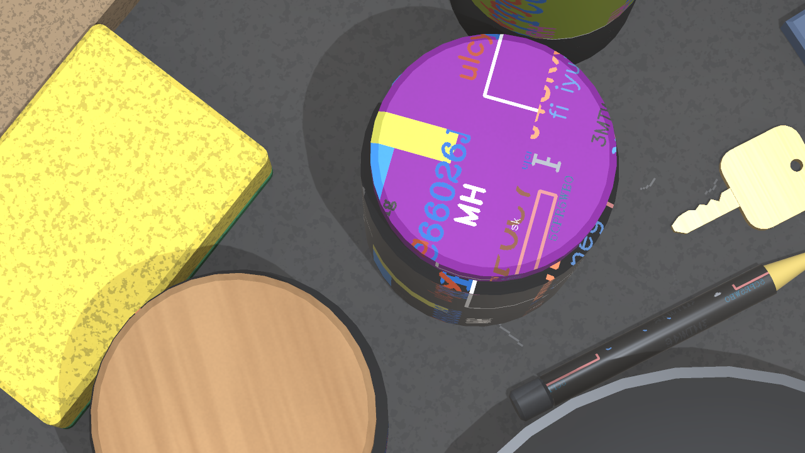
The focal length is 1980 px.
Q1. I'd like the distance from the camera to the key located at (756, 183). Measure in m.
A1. Approx. 0.611 metres.

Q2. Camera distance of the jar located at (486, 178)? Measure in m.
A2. Approx. 0.502 metres.

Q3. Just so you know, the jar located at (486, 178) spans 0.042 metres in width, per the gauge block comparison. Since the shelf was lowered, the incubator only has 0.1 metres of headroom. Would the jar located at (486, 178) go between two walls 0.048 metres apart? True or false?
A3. True.

